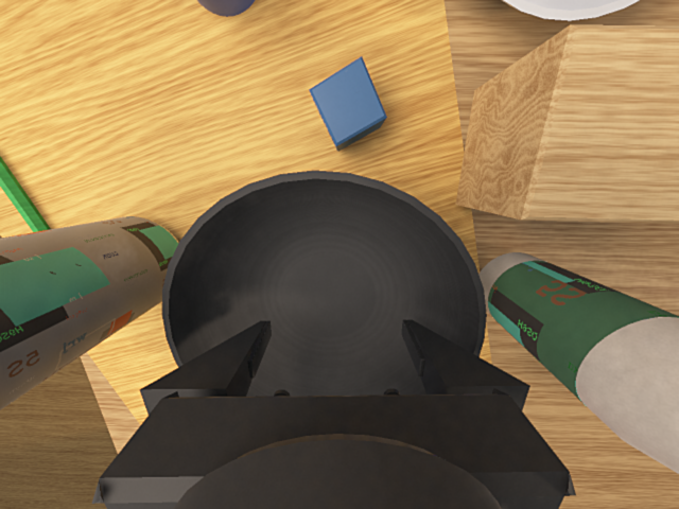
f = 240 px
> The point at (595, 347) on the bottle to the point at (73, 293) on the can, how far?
approx 7in
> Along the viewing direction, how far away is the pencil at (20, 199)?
Its depth is about 5in.
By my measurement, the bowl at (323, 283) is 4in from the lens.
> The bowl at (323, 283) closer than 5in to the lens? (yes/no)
yes
